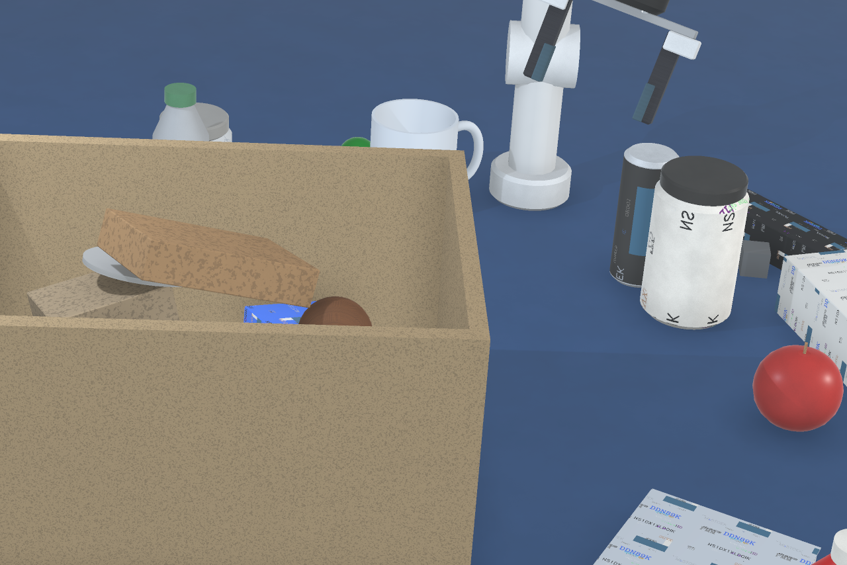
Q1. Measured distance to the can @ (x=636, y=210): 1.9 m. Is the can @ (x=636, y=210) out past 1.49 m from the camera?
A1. Yes

